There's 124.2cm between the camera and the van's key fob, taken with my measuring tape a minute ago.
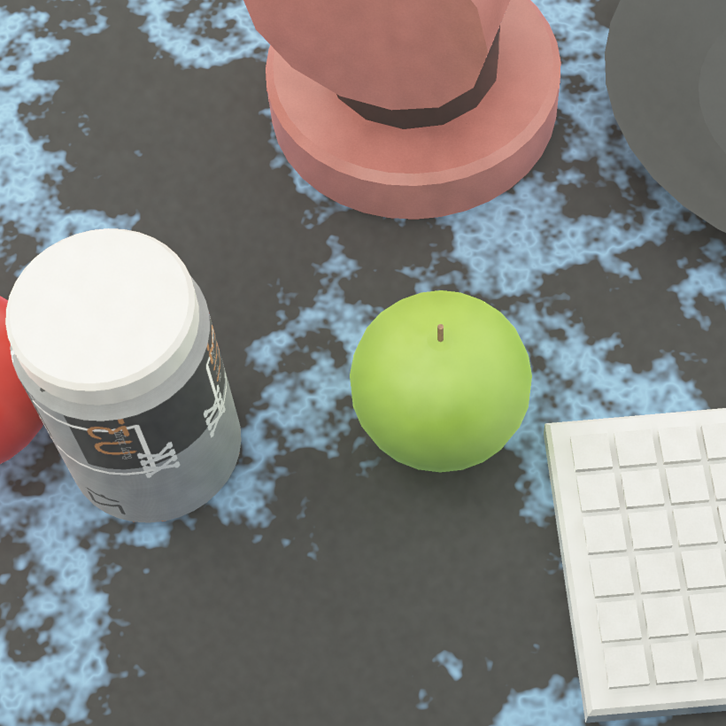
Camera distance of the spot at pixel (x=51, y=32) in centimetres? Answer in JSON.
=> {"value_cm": 76.6}
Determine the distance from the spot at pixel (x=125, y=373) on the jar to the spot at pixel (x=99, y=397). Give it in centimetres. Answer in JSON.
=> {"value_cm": 1.4}
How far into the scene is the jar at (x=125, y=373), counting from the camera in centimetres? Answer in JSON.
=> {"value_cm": 52.1}
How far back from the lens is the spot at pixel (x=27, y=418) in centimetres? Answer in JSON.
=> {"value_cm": 60.6}
